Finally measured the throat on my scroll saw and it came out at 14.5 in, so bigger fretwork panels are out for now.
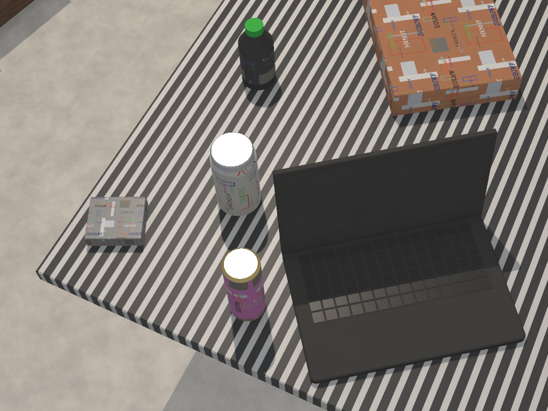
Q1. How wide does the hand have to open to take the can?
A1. 2 in

